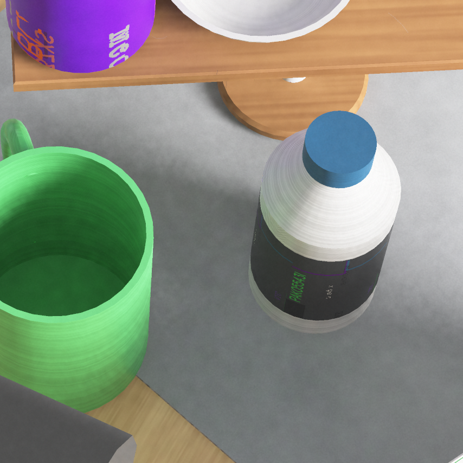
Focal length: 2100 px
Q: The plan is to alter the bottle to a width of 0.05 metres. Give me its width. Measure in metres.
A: 0.06 metres
